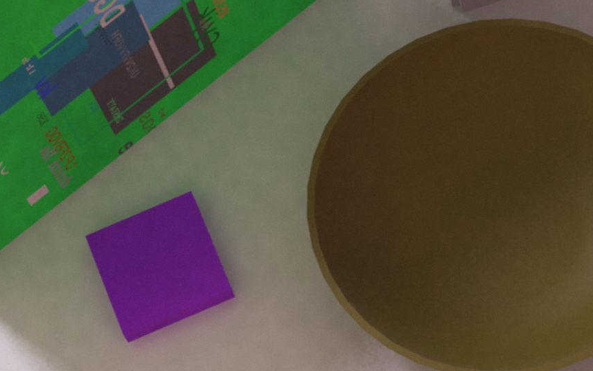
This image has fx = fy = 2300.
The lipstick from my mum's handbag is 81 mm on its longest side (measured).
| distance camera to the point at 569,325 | 897 mm |
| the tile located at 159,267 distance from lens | 934 mm |
